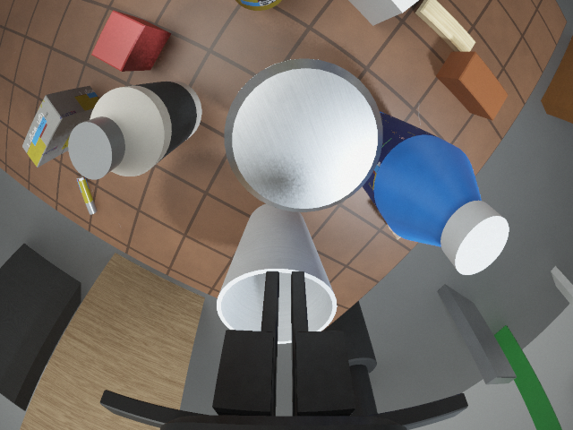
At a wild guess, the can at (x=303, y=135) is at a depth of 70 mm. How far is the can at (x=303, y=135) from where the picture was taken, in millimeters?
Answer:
96 mm
